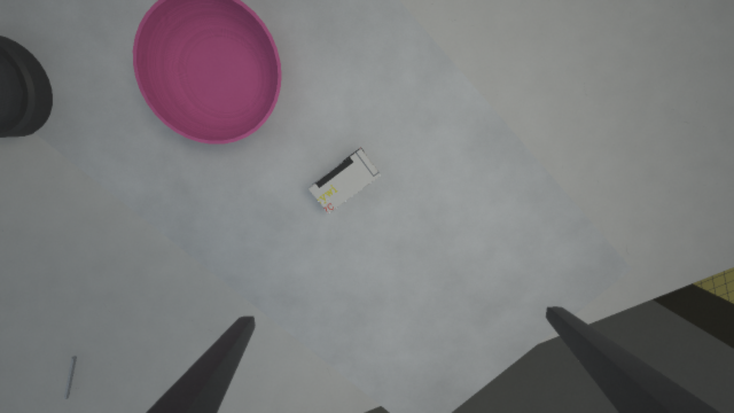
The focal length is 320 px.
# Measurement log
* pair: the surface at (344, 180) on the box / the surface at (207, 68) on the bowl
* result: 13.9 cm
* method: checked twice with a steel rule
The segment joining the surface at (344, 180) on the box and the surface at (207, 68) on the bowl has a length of 13.9 cm.
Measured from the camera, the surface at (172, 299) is 30.8 cm away.
